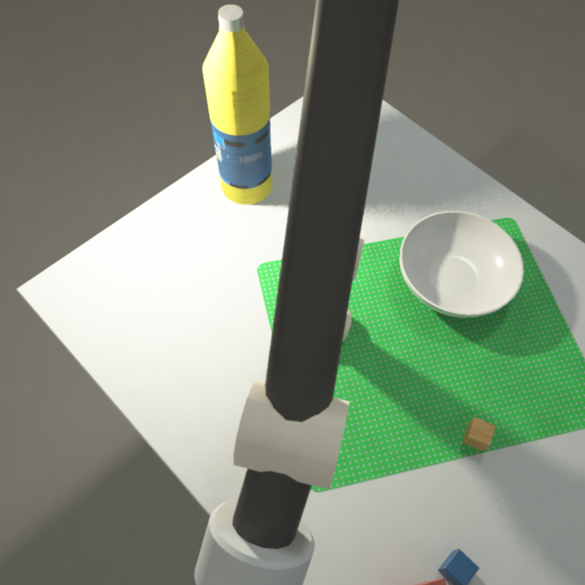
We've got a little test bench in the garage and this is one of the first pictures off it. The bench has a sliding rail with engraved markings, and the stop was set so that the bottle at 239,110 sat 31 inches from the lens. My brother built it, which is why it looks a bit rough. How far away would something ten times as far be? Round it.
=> 310 inches
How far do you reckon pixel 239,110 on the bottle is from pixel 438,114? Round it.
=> 68 inches
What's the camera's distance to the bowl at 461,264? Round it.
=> 36 inches
